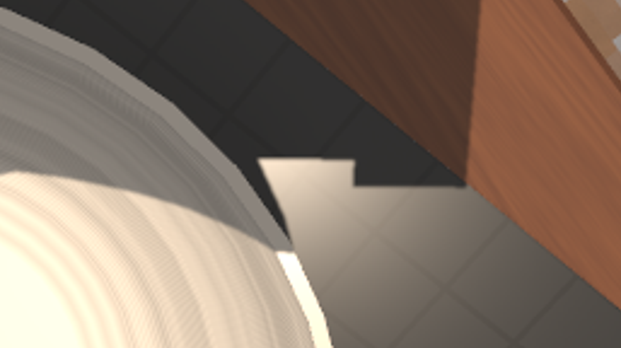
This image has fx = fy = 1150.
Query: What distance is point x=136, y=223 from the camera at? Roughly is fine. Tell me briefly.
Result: Estimated at 24cm.
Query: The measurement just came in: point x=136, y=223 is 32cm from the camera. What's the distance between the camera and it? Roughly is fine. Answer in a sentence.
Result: That's given as 32cm.
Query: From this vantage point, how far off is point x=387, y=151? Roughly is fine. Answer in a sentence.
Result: The camera is 35cm from point x=387, y=151.
